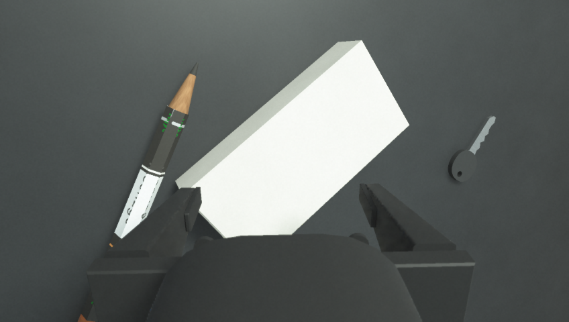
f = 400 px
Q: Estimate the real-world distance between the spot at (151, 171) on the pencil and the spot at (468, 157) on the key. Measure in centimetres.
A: 19.4 cm
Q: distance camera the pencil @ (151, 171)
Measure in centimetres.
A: 17.5 cm
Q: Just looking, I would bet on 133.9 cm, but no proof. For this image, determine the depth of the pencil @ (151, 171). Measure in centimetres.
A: 17.5 cm
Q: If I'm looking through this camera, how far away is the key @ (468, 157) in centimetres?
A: 25.5 cm
